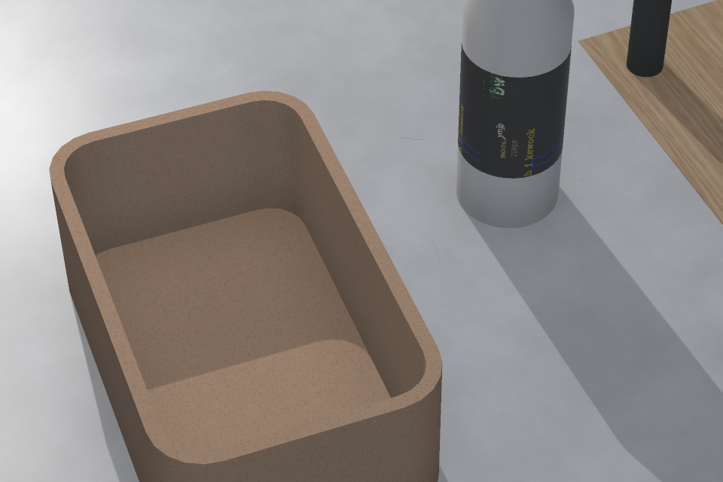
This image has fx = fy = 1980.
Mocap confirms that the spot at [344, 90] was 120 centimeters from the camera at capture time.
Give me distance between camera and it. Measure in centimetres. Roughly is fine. 120 centimeters
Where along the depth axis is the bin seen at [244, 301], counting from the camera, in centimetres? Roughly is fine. 108 centimeters
